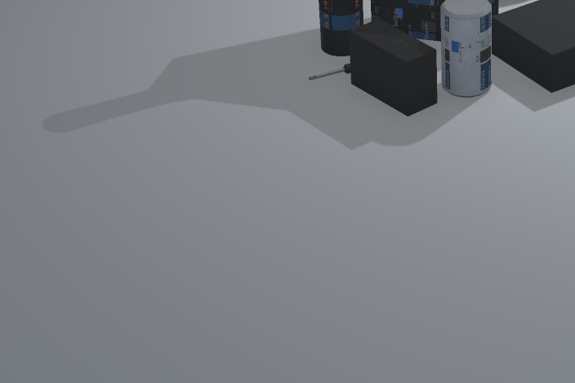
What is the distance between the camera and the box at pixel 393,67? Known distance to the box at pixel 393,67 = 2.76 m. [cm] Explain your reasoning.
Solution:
Depth = 276.0 cm (from the question)
So the depth is 276.0 cm.
